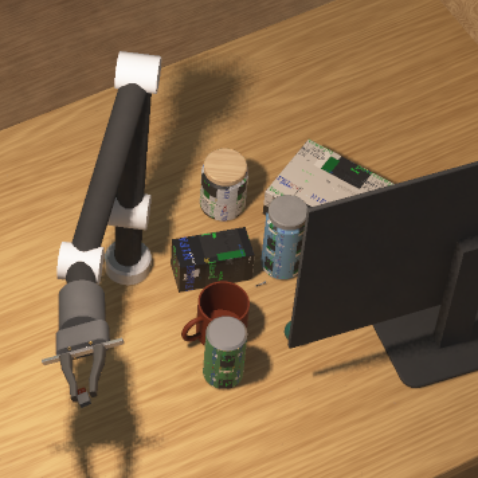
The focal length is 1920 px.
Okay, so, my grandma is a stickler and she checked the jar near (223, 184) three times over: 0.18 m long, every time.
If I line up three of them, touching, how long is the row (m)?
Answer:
That would be 0.54 m.
